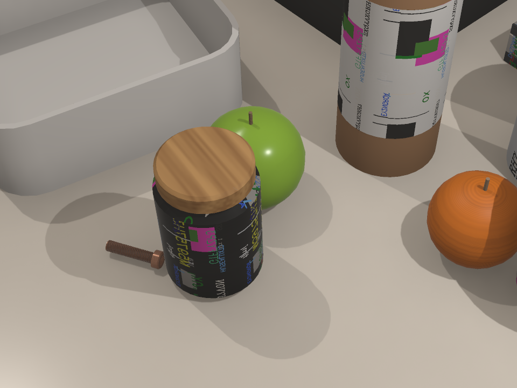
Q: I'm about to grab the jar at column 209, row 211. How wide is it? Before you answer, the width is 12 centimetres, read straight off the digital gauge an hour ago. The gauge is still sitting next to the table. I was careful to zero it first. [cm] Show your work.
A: Real size = 12.0 cm (from the question)
There's nothing to calculate: the width is 12.0 cm.
